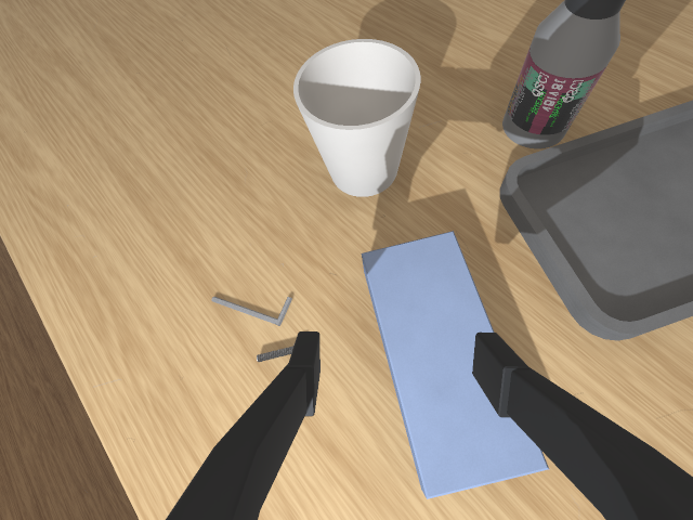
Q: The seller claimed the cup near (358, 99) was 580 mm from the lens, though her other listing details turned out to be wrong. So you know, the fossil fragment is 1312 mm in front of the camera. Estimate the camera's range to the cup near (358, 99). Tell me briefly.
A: Close to 267 mm.
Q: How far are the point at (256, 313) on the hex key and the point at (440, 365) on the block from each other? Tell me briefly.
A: About 124 mm.
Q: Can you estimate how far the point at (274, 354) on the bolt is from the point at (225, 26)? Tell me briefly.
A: About 355 mm apart.
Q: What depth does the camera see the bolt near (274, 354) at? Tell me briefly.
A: Around 232 mm.
